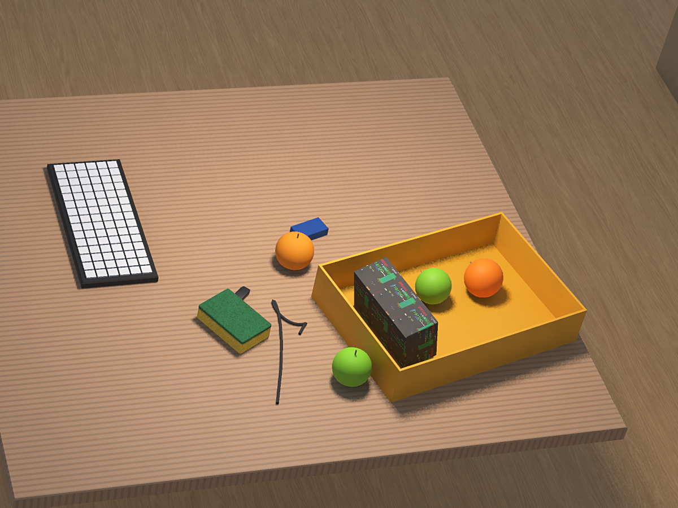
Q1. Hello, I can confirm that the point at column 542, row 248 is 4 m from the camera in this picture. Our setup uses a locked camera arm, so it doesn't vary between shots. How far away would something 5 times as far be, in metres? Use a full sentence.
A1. That comes to 20 m.

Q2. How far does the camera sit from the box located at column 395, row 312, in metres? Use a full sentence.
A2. The camera depth at the box located at column 395, row 312 is 2.87 m.

